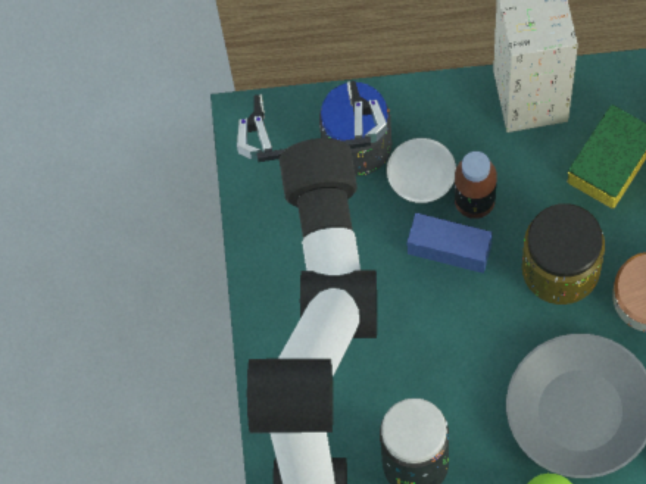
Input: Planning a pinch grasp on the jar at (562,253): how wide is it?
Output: 0.08 m.
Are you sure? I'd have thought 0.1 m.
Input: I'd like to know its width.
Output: 0.08 m.
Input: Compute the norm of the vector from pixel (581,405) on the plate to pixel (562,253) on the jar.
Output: 0.17 m.
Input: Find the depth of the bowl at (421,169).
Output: 2.59 m.
